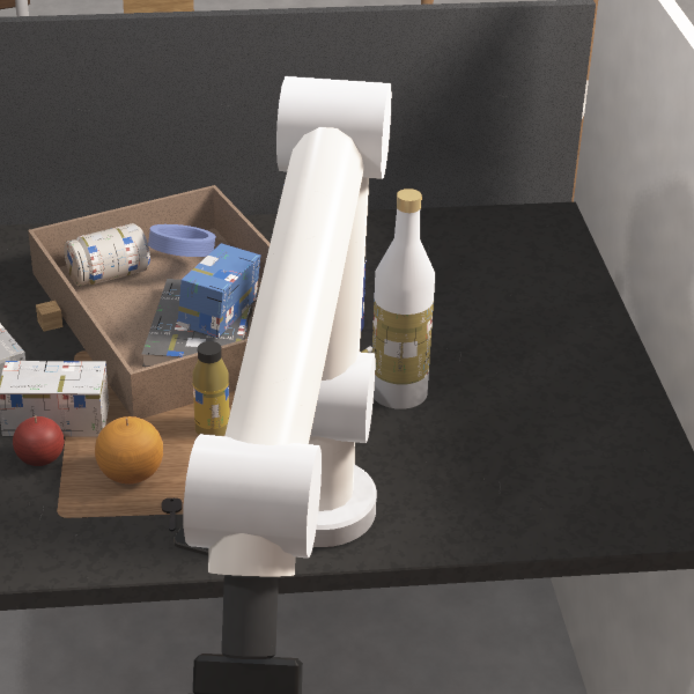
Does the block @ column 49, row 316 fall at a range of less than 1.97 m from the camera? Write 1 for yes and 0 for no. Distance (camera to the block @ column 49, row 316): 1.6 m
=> 1
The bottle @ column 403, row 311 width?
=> 0.06 m wide.
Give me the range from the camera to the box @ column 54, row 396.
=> That's 1.43 m.
